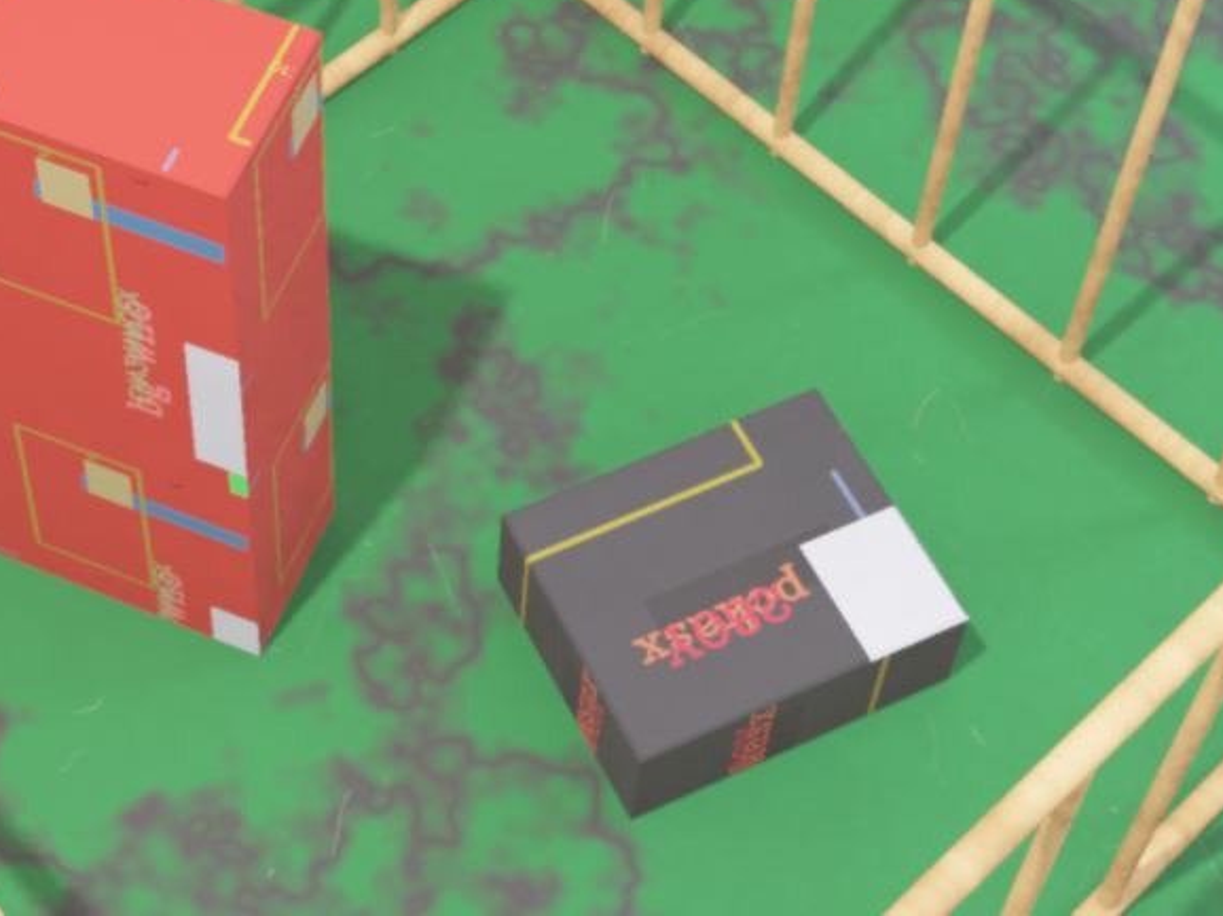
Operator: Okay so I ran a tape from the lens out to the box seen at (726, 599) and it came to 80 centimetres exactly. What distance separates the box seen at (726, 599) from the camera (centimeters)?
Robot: 80 centimetres
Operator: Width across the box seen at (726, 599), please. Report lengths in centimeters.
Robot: 11 centimetres
